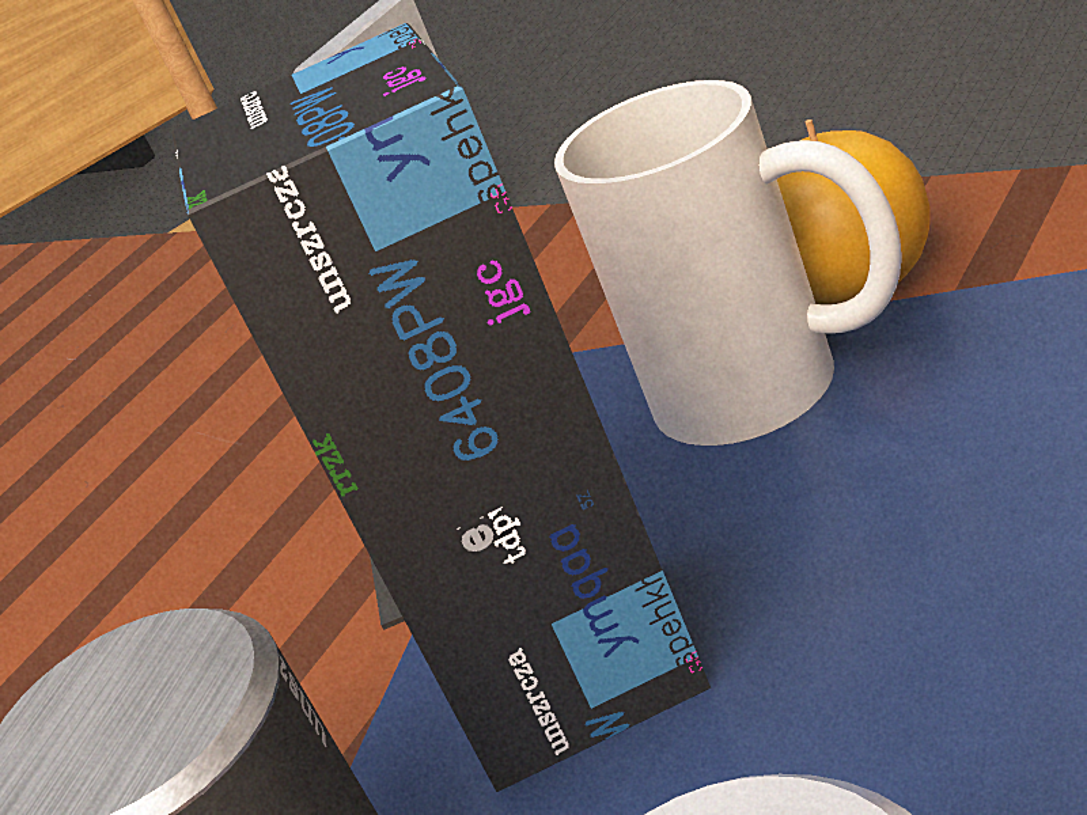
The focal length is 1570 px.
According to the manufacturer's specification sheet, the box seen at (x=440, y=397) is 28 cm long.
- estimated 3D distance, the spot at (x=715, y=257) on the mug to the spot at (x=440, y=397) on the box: 21.3 cm
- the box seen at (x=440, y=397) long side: 28 cm
